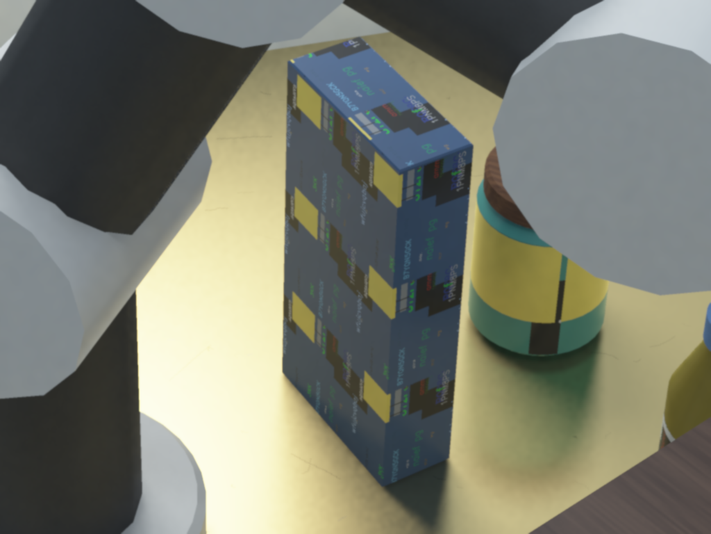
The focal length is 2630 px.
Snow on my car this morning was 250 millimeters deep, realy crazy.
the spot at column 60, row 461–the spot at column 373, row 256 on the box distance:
164 millimeters.
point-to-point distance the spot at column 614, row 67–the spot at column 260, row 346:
466 millimeters.
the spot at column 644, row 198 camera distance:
875 millimeters.
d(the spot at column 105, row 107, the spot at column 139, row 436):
227 millimeters.
